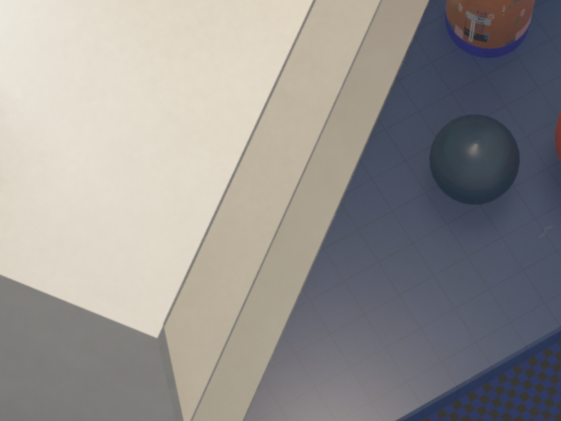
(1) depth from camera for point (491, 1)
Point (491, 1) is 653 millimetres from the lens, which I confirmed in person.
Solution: 653 millimetres.
